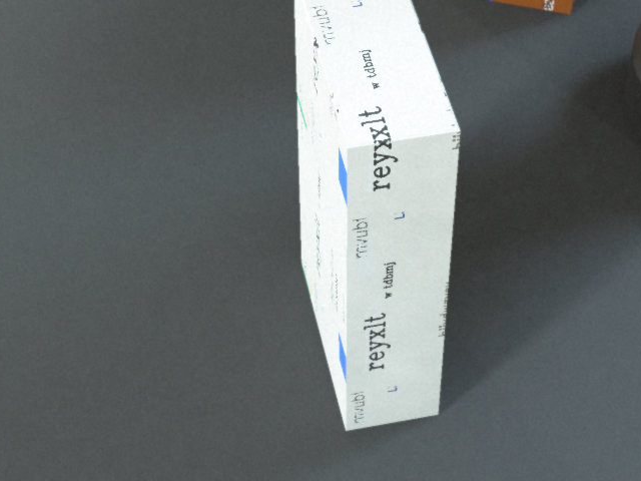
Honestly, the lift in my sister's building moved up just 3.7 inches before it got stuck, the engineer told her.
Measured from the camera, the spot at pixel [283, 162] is 29.1 inches away.
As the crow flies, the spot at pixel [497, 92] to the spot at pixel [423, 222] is 8.8 inches.
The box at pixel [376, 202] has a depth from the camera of 21.4 inches.
